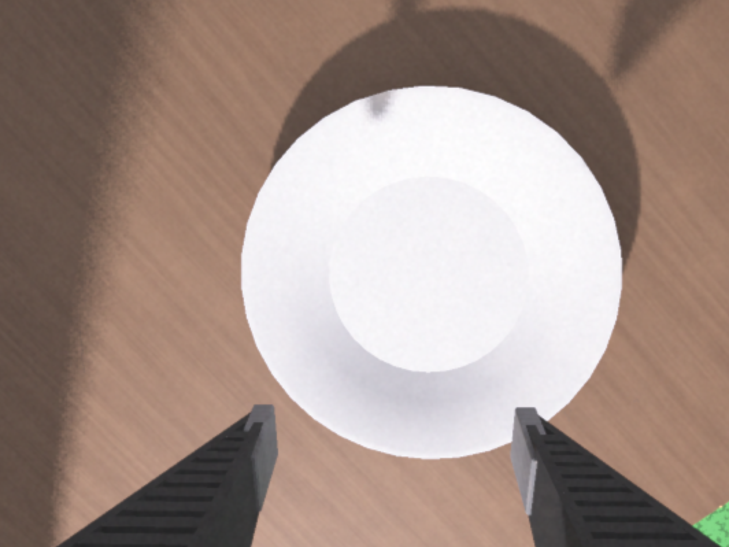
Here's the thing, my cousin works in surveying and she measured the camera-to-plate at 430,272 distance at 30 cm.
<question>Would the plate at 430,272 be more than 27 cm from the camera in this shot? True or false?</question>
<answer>True</answer>
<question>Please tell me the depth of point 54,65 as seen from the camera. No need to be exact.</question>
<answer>31 cm</answer>
